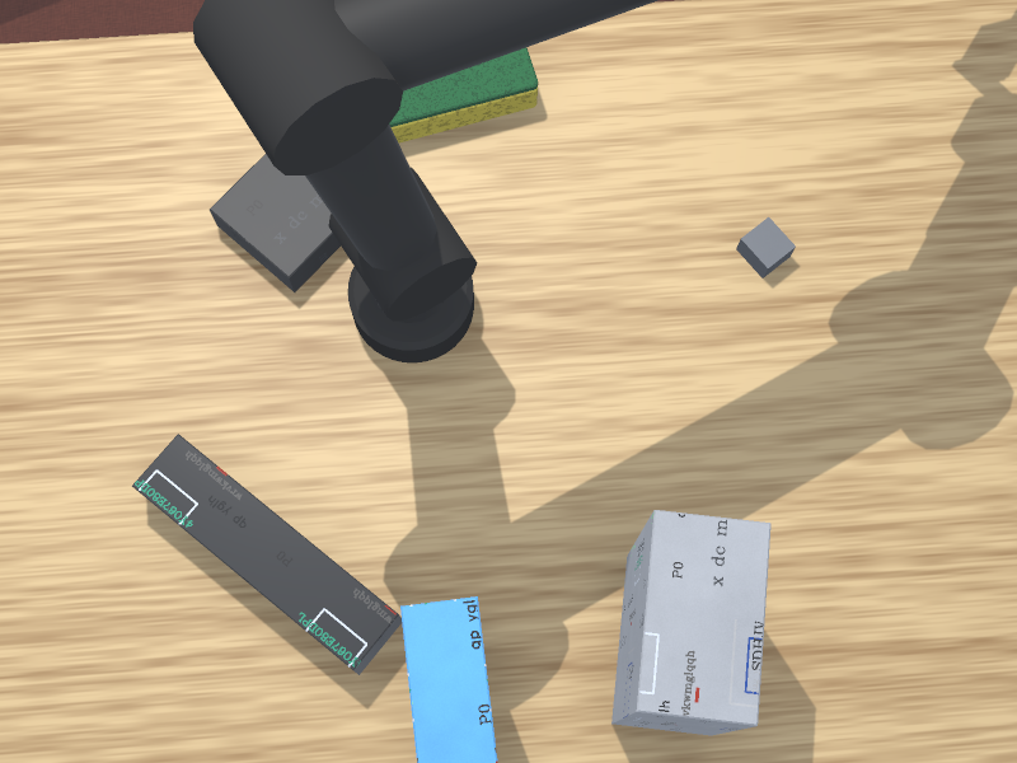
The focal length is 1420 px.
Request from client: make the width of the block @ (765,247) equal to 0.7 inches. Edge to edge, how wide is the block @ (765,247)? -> 1.1 inches.
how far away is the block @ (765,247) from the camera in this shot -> 35.3 inches.
